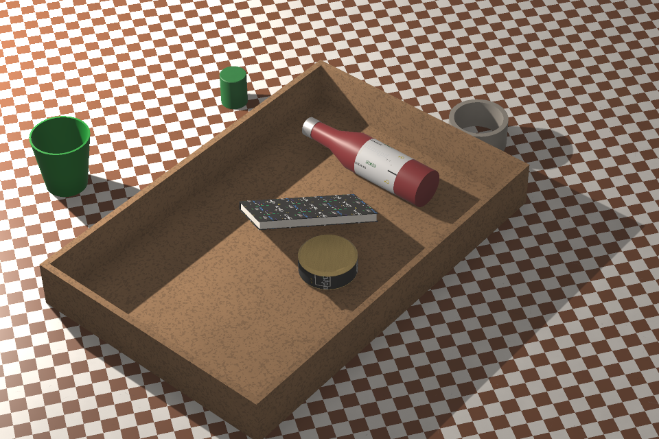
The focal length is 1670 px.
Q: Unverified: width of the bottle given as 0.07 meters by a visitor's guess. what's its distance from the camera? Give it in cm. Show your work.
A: True span ≈ 5.7 cm
Opposite edges: (360, 175), (378, 141)
Span in pixels = √((378 - 360)² + (175 - 141)²) = 38 px
Distance = focal length × true span / span in pixels = 1670 × 5.7 / 38 = 250.5 cm
